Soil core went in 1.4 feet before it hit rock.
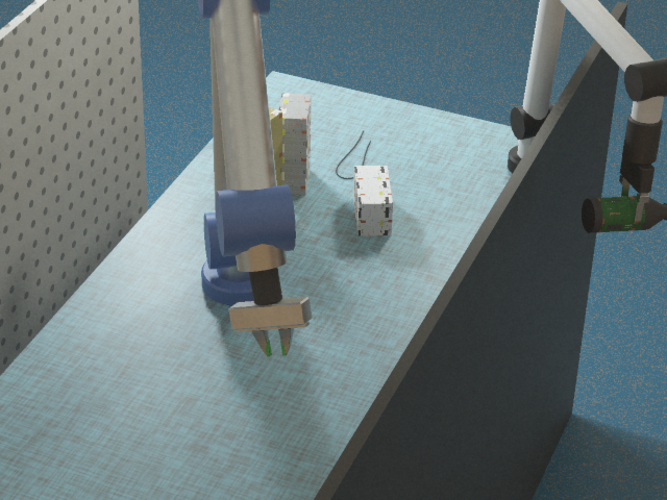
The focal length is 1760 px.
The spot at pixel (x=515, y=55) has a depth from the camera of 17.4 feet.
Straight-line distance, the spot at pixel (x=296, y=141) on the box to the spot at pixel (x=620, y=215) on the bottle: 2.1 feet.
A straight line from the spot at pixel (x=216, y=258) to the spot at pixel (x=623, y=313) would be 5.1 feet long.
